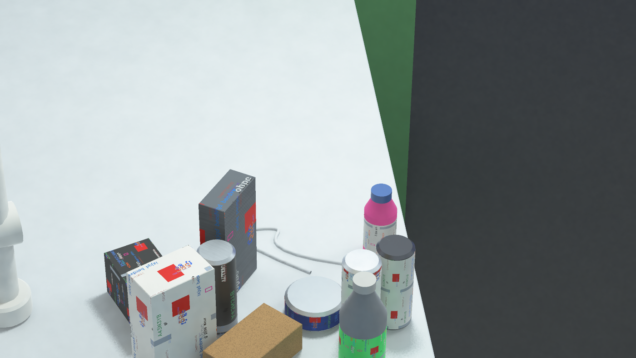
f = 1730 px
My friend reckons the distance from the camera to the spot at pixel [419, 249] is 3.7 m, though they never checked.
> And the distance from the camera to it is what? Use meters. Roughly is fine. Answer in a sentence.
The distance from the camera to the spot at pixel [419, 249] is 3.8 m.
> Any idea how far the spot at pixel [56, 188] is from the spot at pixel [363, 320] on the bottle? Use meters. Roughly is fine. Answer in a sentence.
The segment joining the spot at pixel [363, 320] on the bottle and the spot at pixel [56, 188] has a length of 0.7 m.
